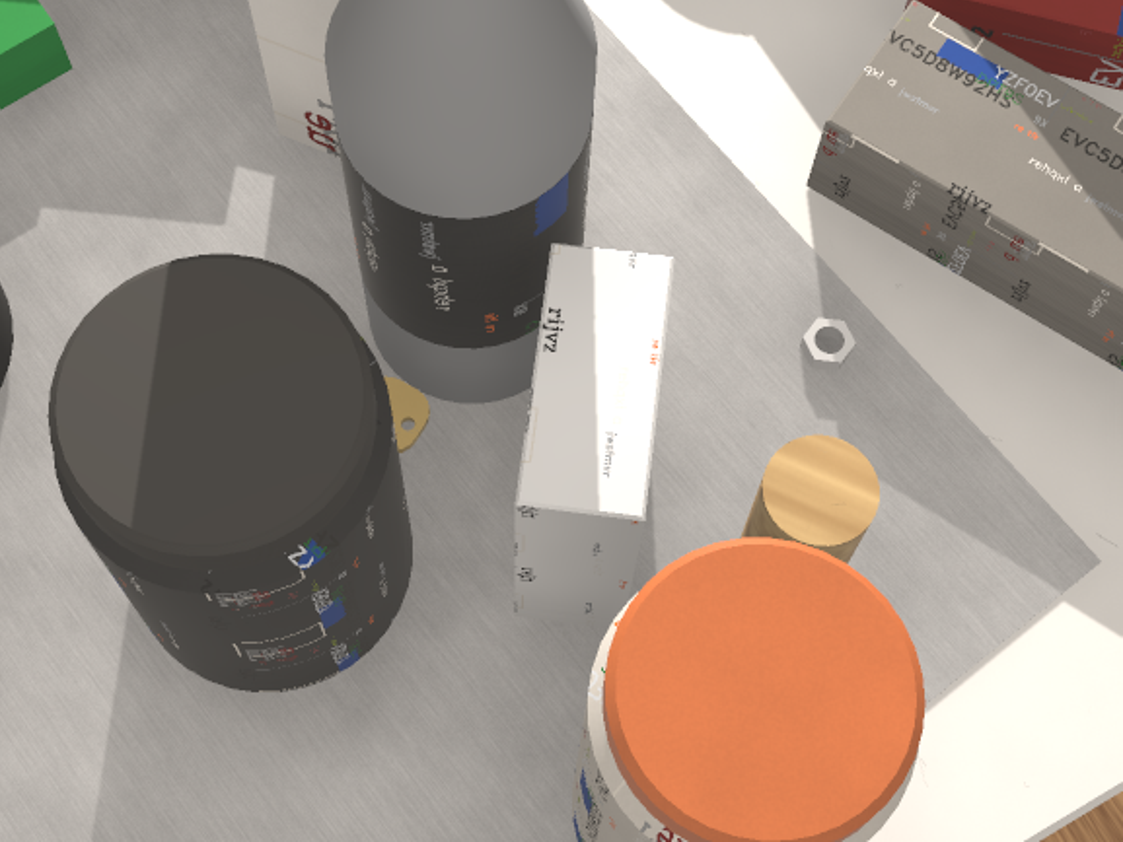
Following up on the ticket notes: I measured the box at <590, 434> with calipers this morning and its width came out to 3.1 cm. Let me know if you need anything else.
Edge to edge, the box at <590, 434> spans 3.1 cm.
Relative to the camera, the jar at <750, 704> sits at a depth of 39.6 cm.
